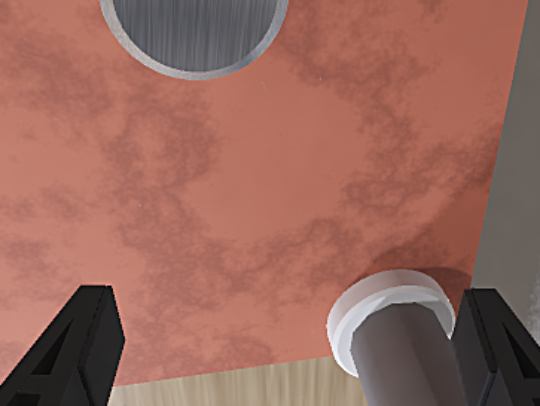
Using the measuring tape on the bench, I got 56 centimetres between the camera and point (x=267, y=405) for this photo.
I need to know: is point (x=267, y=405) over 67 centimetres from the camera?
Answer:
no
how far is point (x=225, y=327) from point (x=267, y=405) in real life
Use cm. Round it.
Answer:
11
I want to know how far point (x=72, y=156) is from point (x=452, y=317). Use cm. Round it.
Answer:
33
